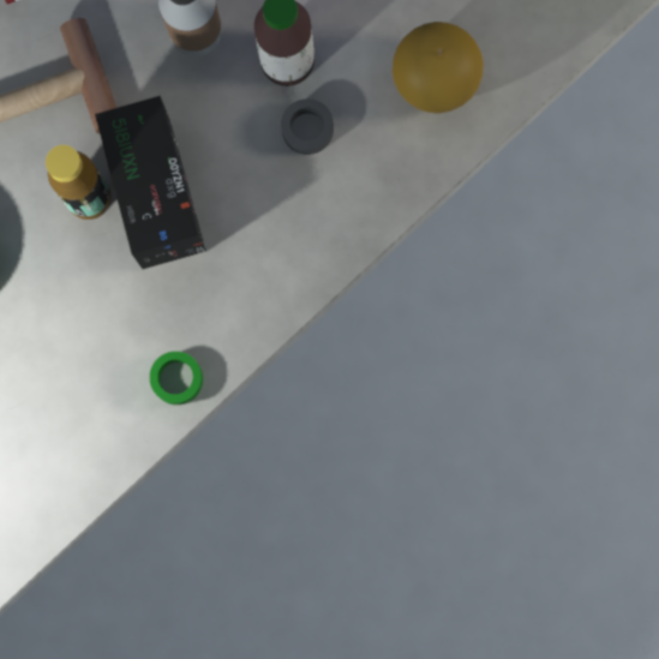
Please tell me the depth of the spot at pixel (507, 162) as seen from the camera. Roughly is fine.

2.3m

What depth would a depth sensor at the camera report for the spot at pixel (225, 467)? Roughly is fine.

2.3m

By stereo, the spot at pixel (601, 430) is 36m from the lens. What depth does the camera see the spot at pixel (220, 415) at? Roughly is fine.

2.3m

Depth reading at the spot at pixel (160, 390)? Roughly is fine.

1.4m

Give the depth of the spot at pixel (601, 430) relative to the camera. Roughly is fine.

36m can't be right. It looks like about 2.2m.

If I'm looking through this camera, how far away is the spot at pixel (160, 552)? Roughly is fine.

2.2m

